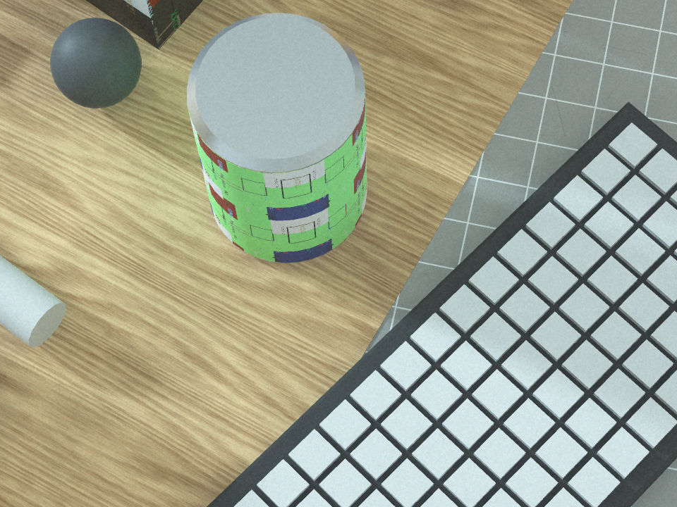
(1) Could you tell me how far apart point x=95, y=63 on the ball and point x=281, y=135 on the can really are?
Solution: 13.4 cm
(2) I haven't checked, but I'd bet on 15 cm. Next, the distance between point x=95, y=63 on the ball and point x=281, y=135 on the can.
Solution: 13.4 cm
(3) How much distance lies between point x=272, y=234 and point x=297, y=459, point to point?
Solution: 10 cm
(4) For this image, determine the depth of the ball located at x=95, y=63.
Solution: 78.3 cm
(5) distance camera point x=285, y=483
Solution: 73.2 cm
